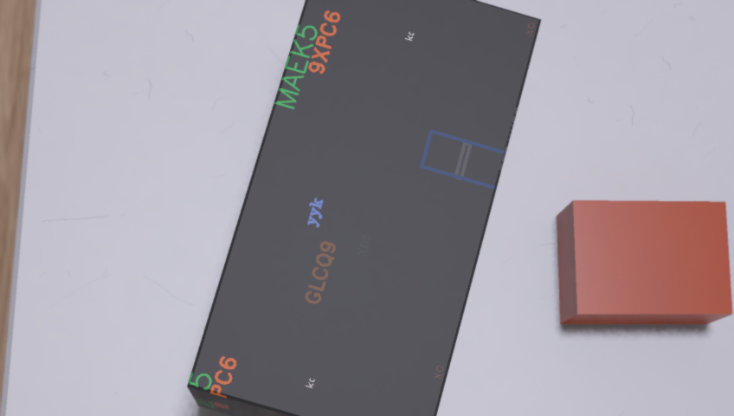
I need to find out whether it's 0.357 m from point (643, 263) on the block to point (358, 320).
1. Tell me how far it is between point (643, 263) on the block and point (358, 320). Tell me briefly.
About 0.109 m, straight-line.
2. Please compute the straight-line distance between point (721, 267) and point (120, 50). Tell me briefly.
Somewhere around 0.202 m.
